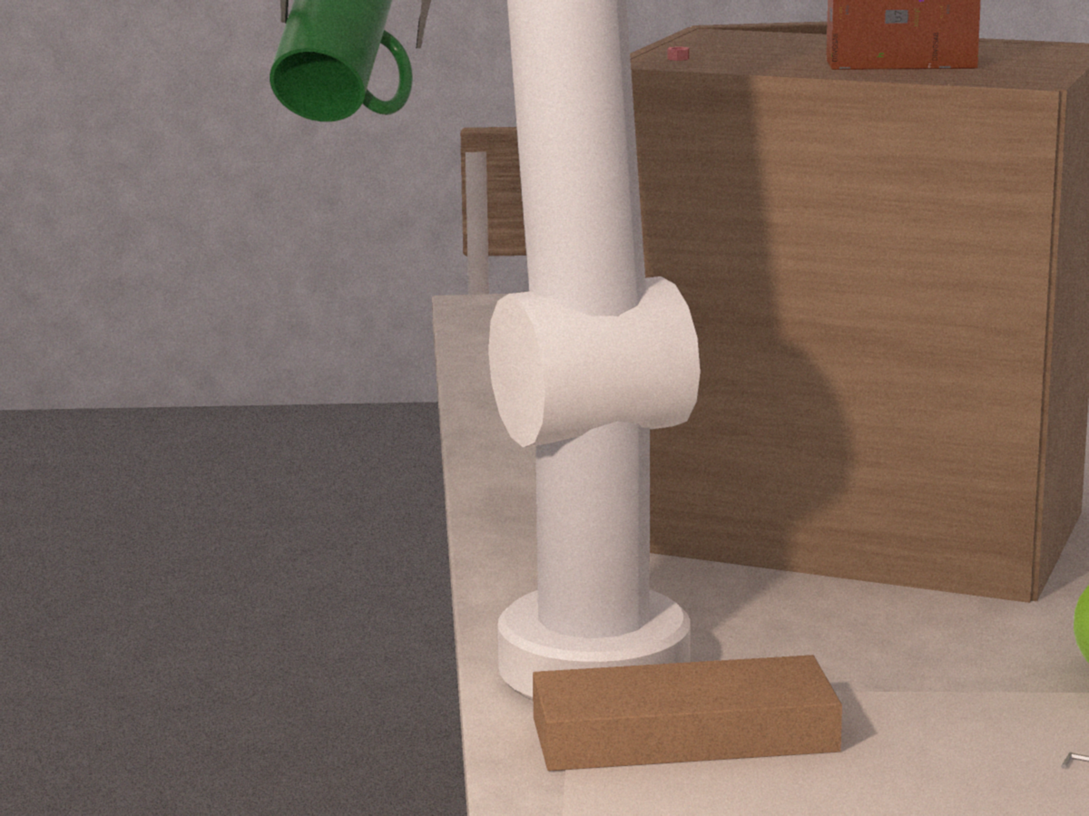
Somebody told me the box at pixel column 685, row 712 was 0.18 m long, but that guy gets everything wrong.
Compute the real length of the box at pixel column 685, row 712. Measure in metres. 0.16 m
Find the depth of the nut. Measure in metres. 1.45 m
